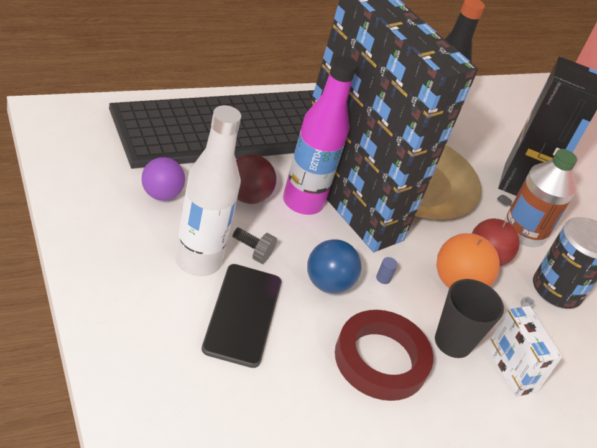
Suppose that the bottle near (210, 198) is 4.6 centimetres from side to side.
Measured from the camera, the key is 103.8 centimetres away.
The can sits 88.4 centimetres from the camera.
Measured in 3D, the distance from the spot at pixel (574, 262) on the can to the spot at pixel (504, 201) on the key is 17.1 centimetres.
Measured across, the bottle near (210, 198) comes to 4.6 centimetres.
